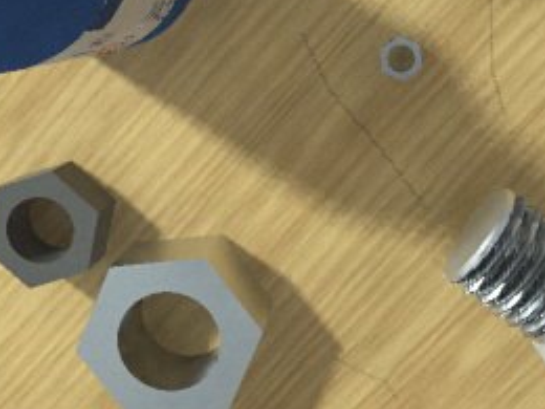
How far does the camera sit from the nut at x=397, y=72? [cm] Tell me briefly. About 20.6 centimetres from the camera.
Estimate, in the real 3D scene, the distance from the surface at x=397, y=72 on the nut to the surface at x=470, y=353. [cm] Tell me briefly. Just about 7.6 centimetres.
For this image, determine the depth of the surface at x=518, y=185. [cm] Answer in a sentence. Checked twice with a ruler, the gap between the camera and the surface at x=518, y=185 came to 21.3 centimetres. That's 21.3 centimetres.
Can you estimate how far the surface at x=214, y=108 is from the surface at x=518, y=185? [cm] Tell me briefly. 7.8 centimetres
